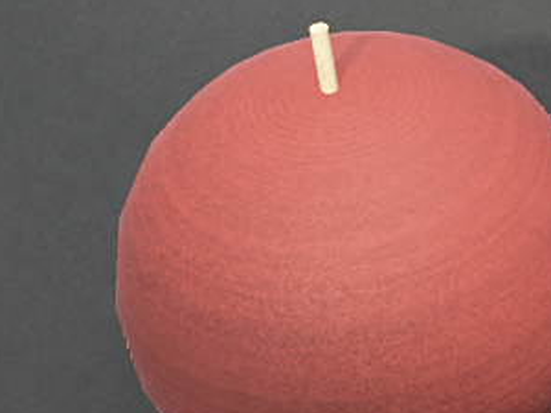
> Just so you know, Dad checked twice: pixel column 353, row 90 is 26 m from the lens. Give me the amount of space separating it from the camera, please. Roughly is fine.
Roughly 26 centimeters. The 26 m figure must have the wrong number or unit.
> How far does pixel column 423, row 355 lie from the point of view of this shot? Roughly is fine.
Approx. 24 centimeters.
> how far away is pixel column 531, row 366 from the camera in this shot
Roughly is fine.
Approx. 25 centimeters.
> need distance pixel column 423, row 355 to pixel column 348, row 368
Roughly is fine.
Approx. 1 centimeter.
